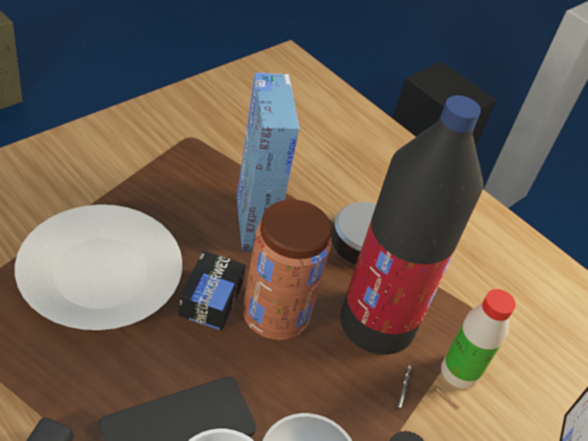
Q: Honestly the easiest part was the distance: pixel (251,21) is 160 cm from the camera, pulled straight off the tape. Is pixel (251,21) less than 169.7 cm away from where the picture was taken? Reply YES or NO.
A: YES
